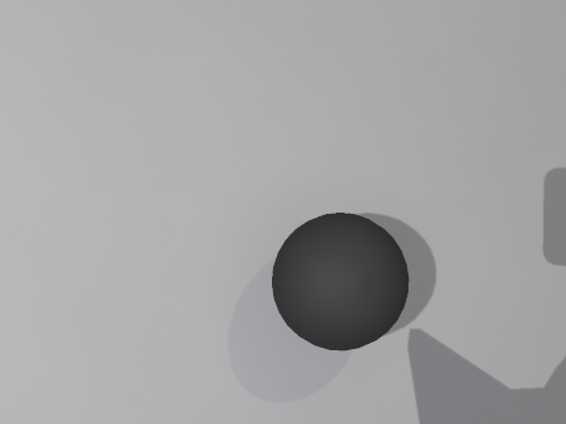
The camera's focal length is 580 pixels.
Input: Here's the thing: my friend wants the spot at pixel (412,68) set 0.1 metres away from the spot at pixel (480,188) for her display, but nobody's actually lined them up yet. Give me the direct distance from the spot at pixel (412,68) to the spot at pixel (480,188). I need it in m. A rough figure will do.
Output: 0.07 metres
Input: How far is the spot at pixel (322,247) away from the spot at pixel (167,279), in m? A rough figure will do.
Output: 0.08 metres
